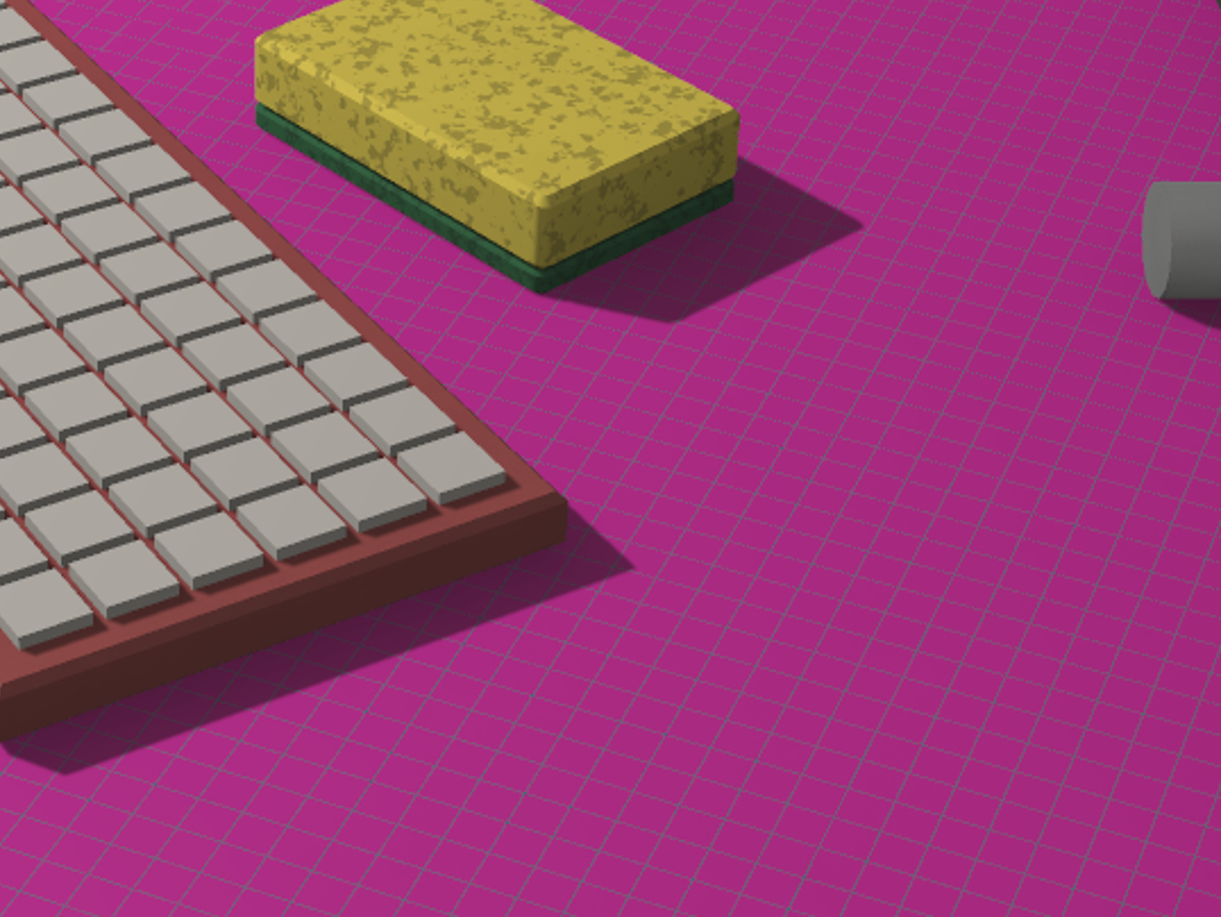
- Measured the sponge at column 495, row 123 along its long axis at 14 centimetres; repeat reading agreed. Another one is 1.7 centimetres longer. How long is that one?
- 15.7 centimetres
